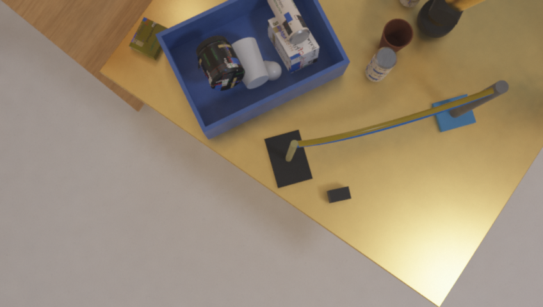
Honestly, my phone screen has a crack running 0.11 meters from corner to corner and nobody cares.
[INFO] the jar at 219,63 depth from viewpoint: 1.3 meters.
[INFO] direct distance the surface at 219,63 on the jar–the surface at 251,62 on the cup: 0.1 meters.
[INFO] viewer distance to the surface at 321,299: 2.2 meters.
